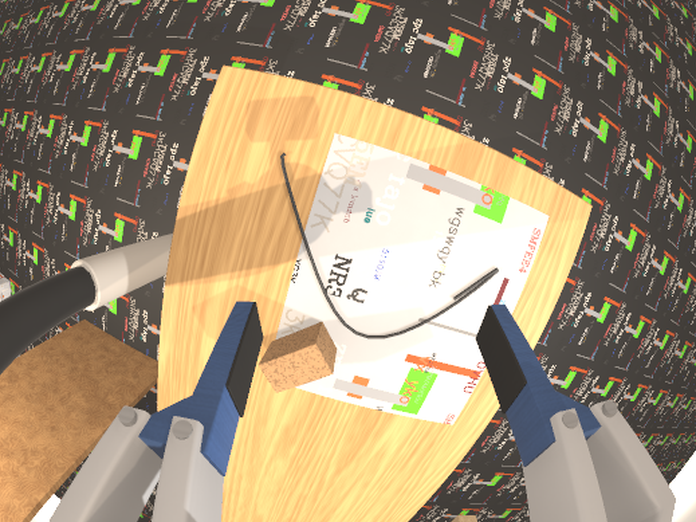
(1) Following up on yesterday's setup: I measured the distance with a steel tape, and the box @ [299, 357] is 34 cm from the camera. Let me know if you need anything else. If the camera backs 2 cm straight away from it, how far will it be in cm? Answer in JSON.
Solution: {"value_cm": 36}
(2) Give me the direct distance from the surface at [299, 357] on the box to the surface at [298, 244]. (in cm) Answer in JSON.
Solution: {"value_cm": 13.6}
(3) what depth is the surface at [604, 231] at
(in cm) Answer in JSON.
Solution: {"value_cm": 101.7}
